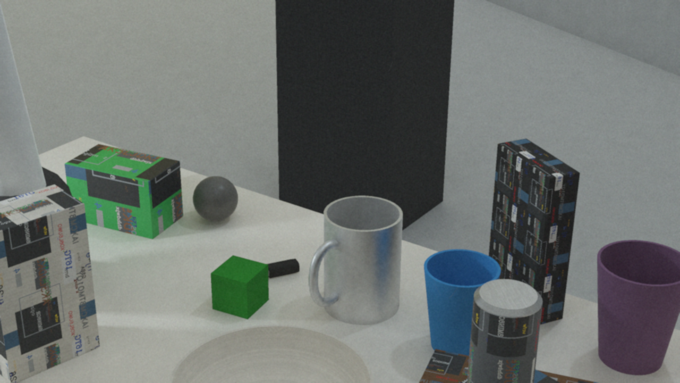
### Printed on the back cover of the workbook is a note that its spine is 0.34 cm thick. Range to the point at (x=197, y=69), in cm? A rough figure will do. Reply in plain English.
Seen from the camera, the point at (x=197, y=69) lies at a depth of 422 cm.

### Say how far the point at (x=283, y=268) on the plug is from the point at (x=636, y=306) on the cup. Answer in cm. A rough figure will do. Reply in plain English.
Measured point to point, the point at (x=283, y=268) on the plug and the point at (x=636, y=306) on the cup are 40 cm apart.

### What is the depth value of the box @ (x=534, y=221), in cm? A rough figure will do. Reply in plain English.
The box @ (x=534, y=221) is at a depth of 106 cm.

